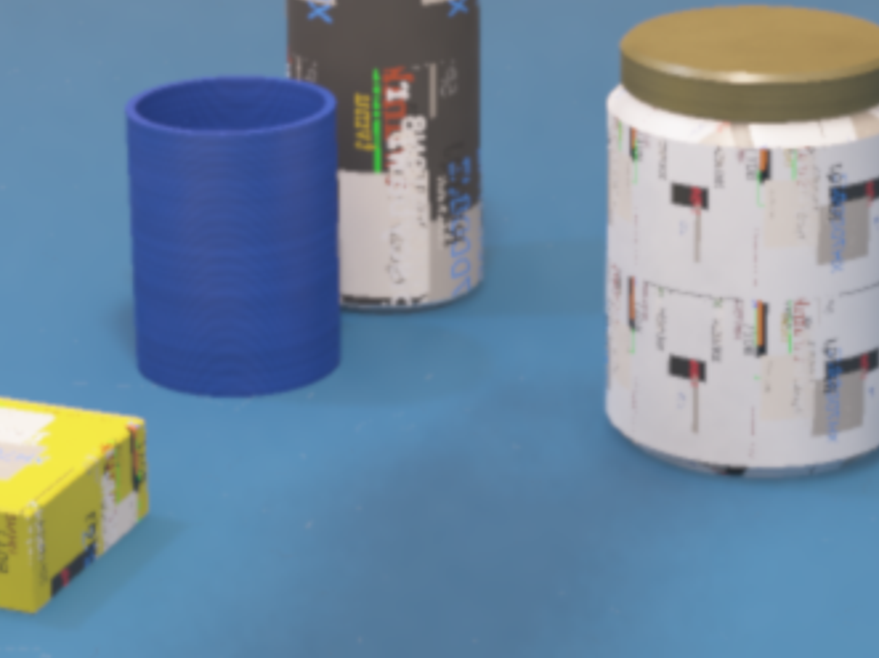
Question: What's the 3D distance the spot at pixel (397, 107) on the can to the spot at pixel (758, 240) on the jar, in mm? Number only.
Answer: 175

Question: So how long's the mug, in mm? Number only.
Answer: 109

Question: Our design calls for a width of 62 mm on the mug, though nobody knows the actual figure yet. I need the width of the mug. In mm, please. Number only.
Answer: 66

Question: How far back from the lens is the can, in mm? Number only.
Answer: 972

